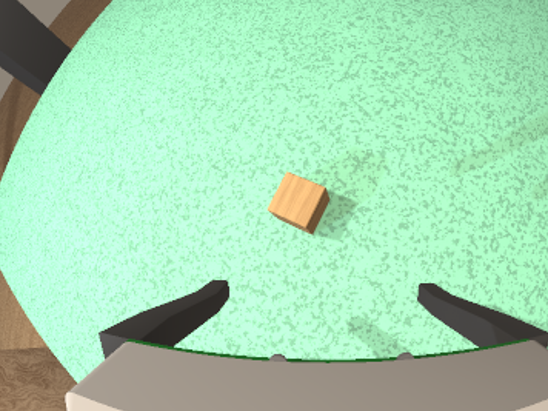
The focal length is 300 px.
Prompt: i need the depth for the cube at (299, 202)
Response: 23 cm

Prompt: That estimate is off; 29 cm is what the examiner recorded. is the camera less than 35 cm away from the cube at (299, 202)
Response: yep

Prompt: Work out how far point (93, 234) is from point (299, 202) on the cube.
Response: 34 cm

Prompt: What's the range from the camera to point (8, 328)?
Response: 179 cm

